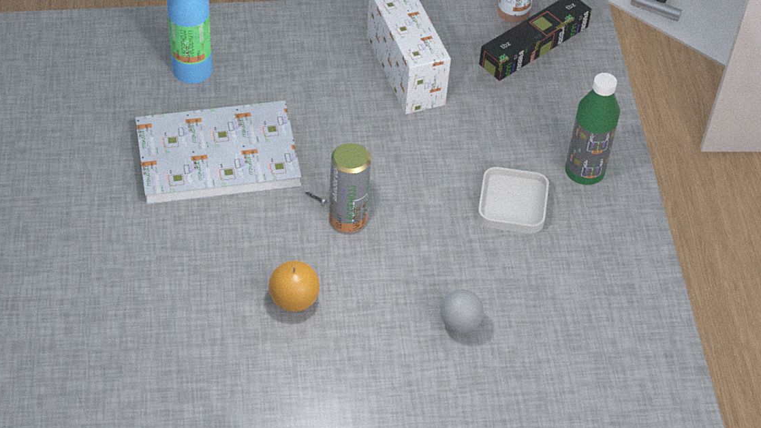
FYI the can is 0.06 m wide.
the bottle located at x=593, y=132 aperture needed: 0.06 m.
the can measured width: 0.06 m.
